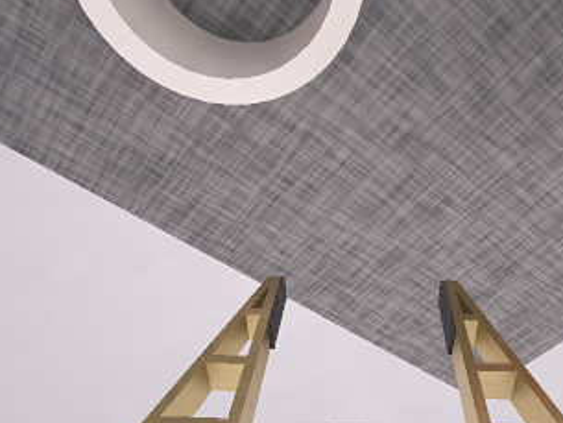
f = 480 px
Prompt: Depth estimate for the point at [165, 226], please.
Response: It's 27.8 centimeters away.

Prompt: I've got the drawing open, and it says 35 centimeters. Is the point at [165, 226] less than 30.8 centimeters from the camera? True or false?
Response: false

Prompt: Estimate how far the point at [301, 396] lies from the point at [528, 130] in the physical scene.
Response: It comes to 178.8 centimeters.

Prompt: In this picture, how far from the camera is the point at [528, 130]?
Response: That's 28.4 centimeters.

